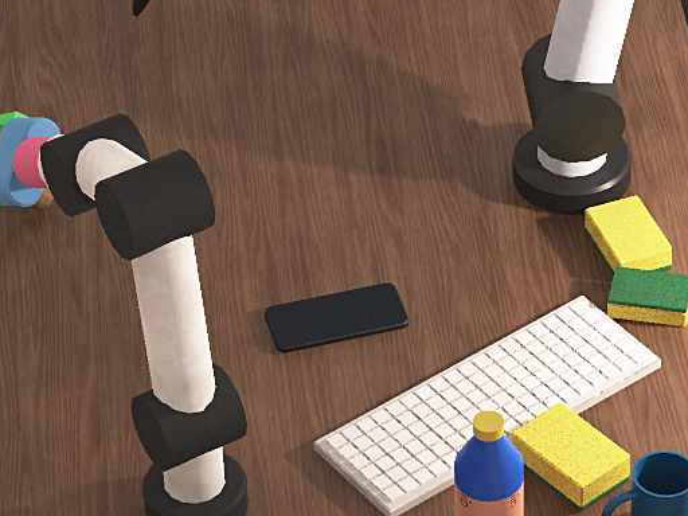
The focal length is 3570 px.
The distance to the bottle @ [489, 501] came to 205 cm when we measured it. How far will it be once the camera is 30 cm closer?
It works out to 175 cm.
